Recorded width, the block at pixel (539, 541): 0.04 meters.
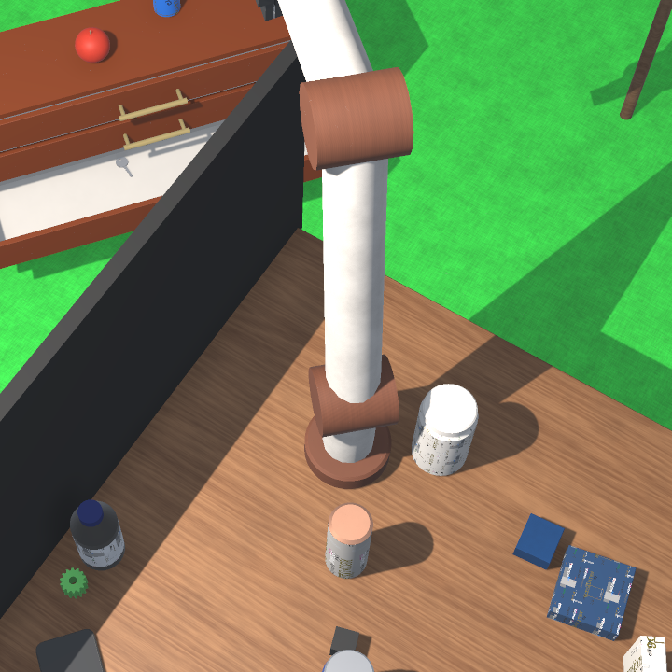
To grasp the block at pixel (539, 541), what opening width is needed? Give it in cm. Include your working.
Physical size = 4.0 cm (from the question)
So the width is 4.0 cm.
